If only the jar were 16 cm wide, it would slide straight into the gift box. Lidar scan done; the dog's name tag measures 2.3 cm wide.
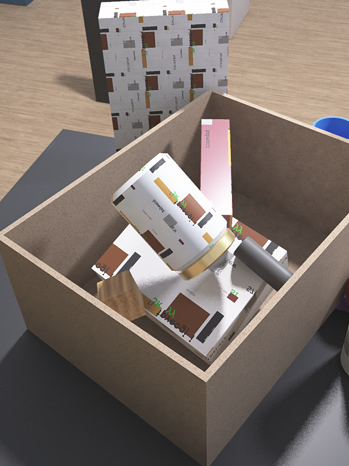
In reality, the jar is 8 cm wide.
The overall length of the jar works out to 13 cm.
